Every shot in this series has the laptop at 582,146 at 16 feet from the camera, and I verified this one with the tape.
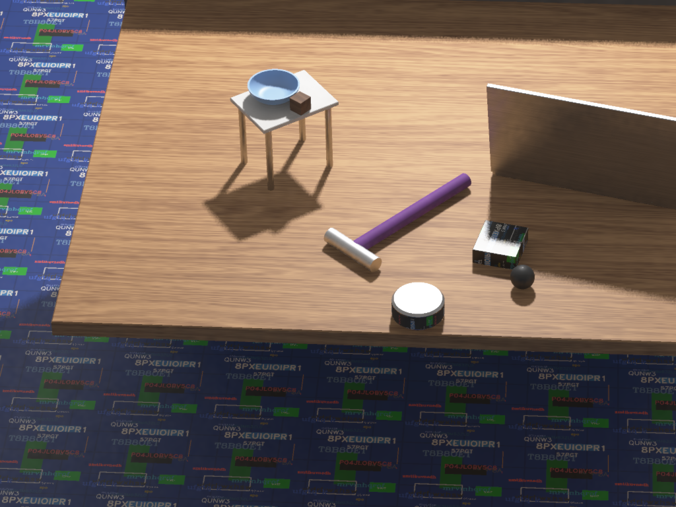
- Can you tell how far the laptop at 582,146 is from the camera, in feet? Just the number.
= 16
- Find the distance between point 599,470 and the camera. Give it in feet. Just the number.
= 17.5
